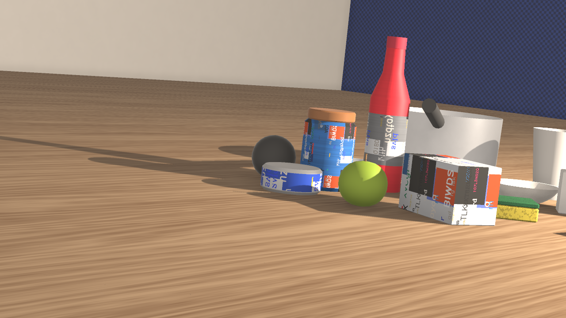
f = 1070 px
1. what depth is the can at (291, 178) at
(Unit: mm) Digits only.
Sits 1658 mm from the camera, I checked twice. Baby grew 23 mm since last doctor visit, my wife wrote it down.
1658
